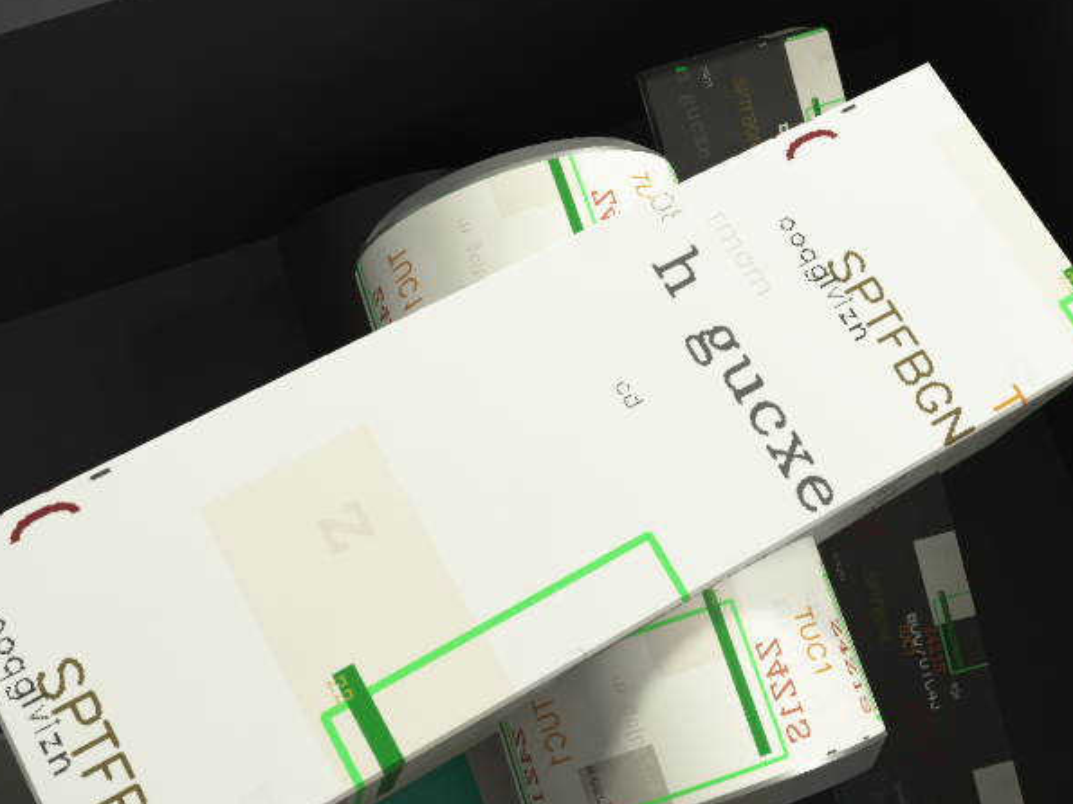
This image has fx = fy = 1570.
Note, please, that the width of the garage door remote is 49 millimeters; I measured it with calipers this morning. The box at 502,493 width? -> About 64 millimeters
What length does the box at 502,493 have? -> About 196 millimeters
